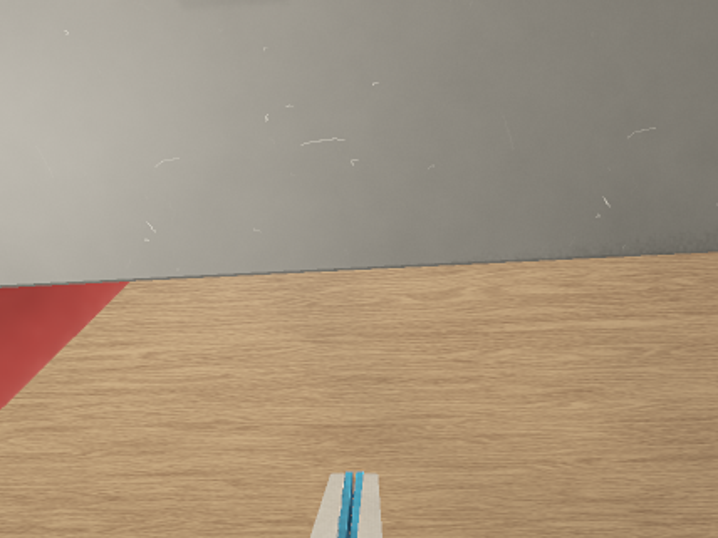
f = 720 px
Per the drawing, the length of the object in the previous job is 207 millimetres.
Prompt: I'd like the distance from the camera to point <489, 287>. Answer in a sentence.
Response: The camera is 969 millimetres from point <489, 287>.

